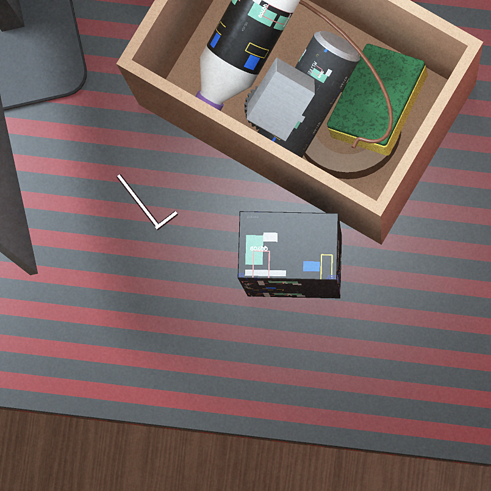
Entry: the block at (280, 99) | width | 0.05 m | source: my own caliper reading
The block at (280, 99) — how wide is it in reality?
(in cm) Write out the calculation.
True span = 5.0 cm (as stated)
Answer: 5.0 cm
